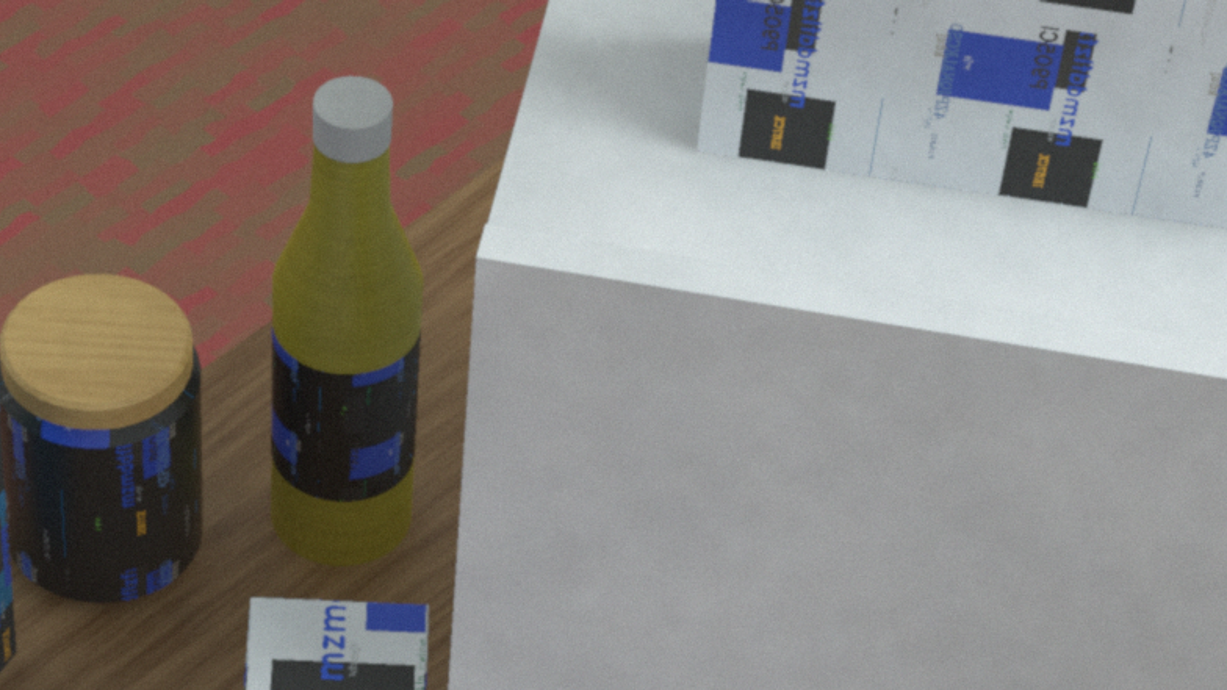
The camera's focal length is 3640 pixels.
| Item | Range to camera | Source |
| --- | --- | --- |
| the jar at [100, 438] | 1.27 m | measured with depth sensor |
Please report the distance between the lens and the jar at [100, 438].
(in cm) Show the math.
Distance = 127.0 cm (your figure)
There's nothing to calculate: the depth is 127.0 cm.
